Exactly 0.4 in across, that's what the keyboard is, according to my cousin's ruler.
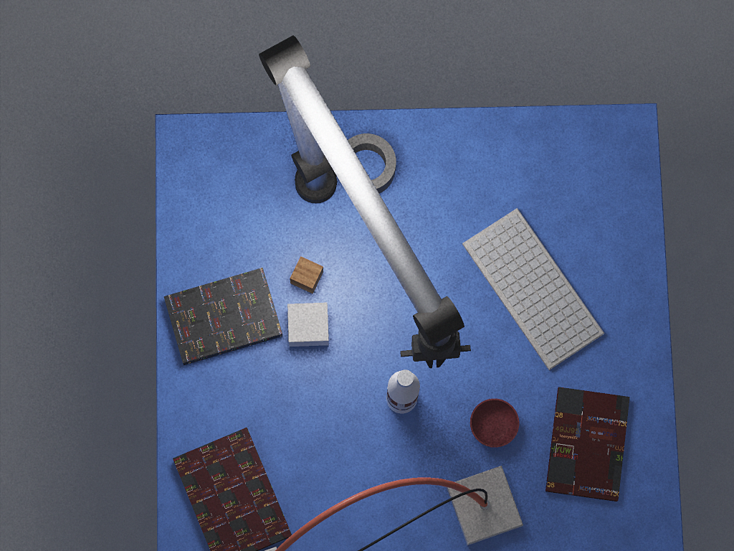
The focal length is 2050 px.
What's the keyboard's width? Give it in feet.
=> I think there's been a mix-up: it looks like 0.4 feet, not 0.4 in.
